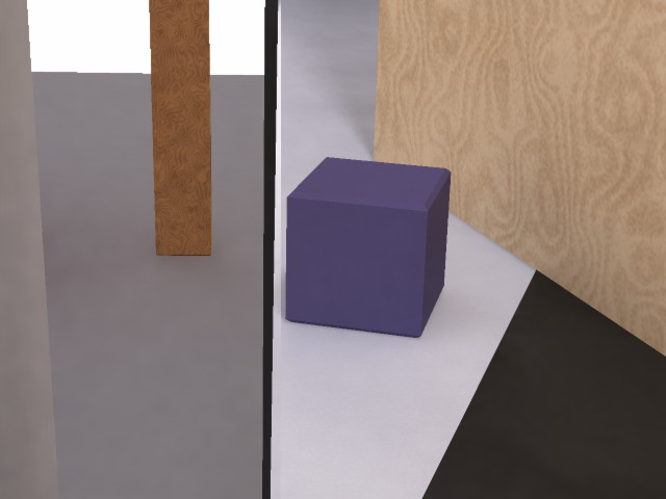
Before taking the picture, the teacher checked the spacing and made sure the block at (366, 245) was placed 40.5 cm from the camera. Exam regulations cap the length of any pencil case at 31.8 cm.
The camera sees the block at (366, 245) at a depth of 40.5 cm.
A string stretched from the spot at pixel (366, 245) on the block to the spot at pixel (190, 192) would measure 346.6 cm.
